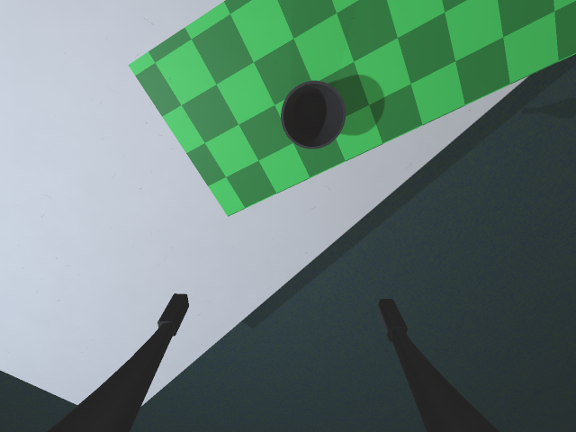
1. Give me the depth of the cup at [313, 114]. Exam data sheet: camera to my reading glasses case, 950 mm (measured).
Roughly 397 mm.
